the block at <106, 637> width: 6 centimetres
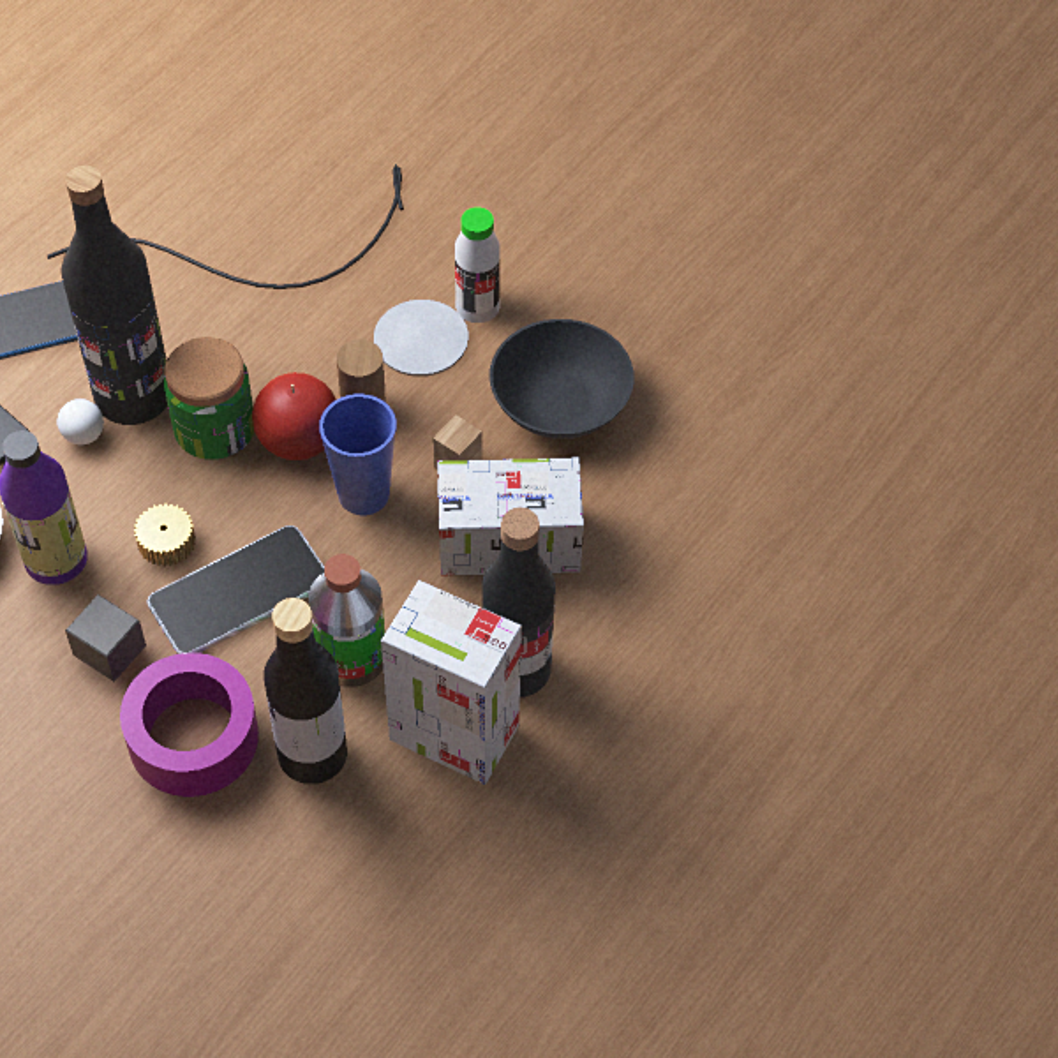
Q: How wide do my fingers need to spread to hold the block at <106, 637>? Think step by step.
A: Physical size ~ 6.0 cm (as stated)
No estimate is needed, so the answer is 6.0 cm.
